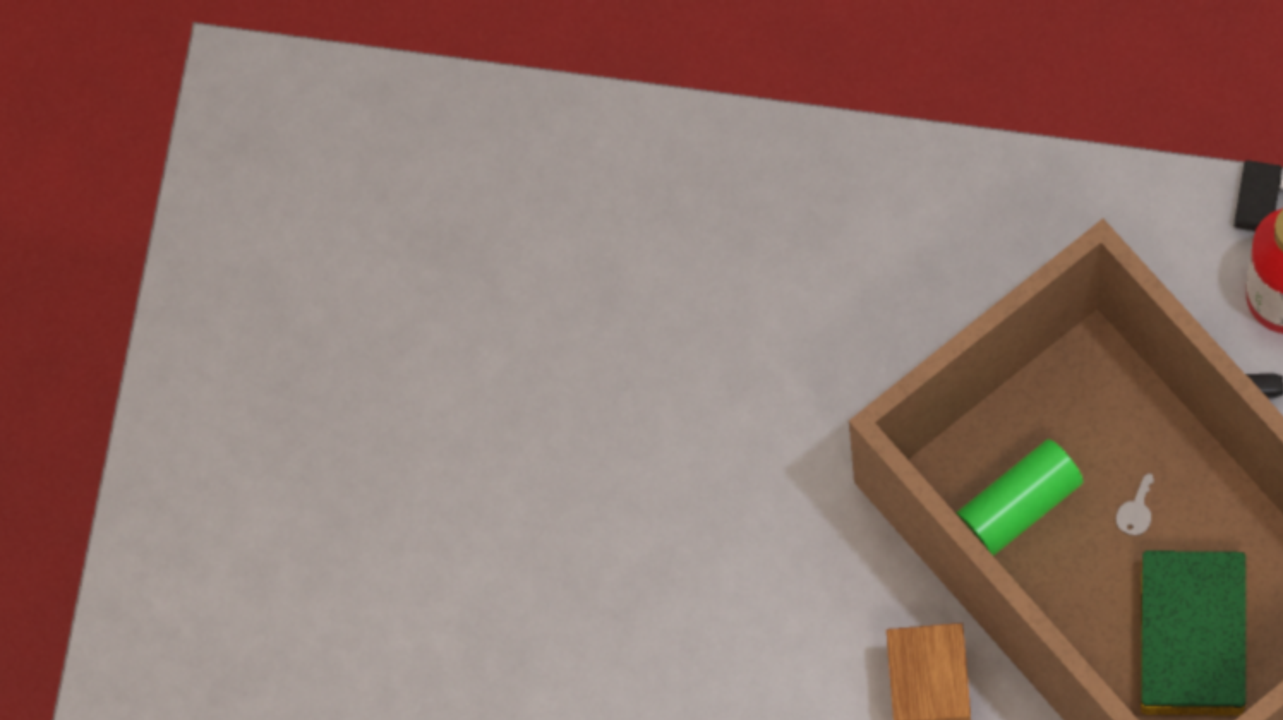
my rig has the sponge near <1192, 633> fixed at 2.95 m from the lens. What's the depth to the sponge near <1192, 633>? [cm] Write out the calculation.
Depth: about 295.0 cm, as given
So the depth is 295.0 cm.
